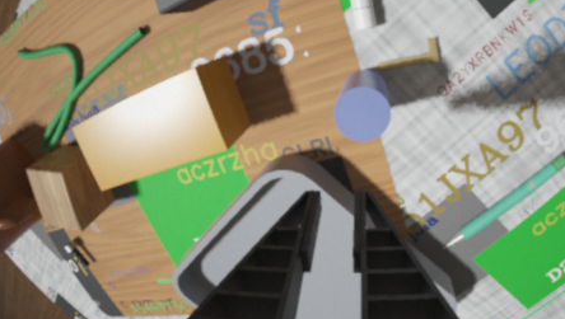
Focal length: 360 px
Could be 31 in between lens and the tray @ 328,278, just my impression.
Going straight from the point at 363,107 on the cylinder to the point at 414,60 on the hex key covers 2 in.
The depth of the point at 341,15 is 7 in.
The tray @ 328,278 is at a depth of 10 in.
